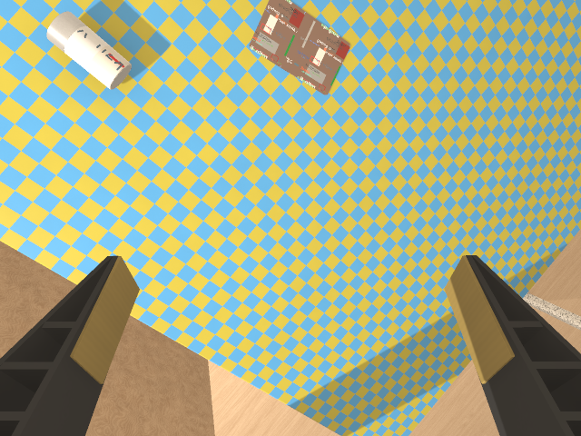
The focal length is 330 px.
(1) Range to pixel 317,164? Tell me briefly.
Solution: Close to 13.3 inches.
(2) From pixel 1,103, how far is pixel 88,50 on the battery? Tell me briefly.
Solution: Estimated: 3.3 inches.
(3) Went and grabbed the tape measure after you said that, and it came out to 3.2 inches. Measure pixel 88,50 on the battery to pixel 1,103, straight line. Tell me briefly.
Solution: 3.2 inches
